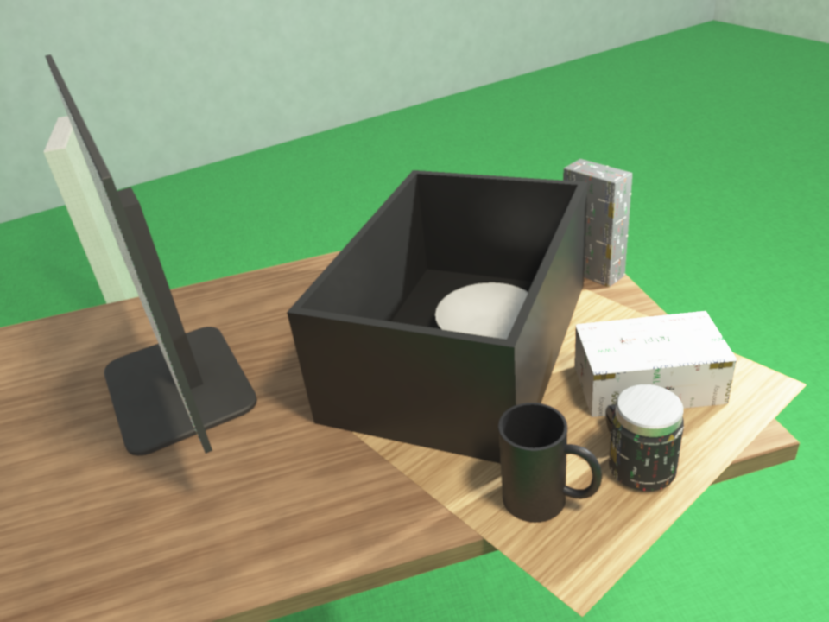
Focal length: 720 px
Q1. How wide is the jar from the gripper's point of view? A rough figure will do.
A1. 3 inches

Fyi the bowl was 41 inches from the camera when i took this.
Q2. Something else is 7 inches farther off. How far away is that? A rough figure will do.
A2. 48 inches

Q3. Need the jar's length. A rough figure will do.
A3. 4 inches

